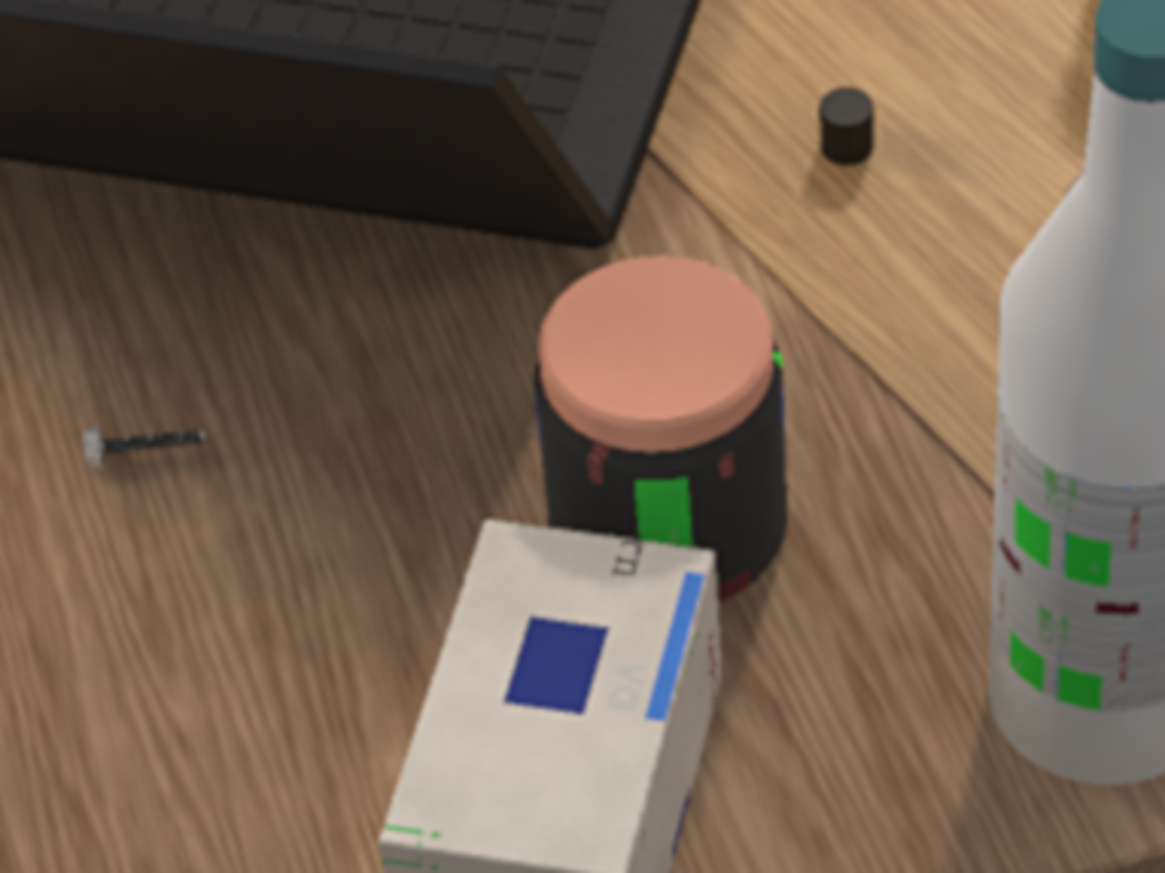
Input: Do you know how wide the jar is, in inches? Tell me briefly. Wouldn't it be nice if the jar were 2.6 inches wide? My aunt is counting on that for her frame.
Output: Around 3.1 inches across.
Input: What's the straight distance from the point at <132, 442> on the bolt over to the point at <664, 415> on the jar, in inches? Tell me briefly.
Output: Around 8.8 inches.
